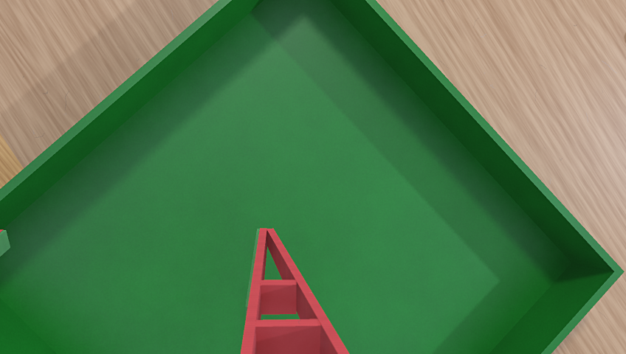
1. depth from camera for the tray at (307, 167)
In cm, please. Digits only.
21.8
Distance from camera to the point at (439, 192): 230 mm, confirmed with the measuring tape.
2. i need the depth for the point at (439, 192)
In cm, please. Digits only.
23
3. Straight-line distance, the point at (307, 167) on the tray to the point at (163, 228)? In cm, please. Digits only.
7.4
